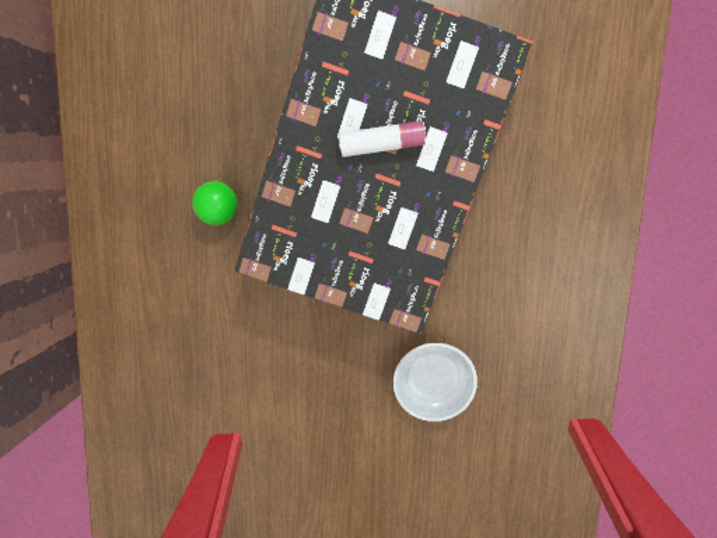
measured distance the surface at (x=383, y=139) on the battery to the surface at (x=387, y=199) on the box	2 inches
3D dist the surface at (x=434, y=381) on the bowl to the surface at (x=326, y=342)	4.6 inches
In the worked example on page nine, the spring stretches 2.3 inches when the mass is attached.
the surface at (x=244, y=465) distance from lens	21.9 inches
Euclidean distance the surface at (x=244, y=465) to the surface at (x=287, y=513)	2.8 inches
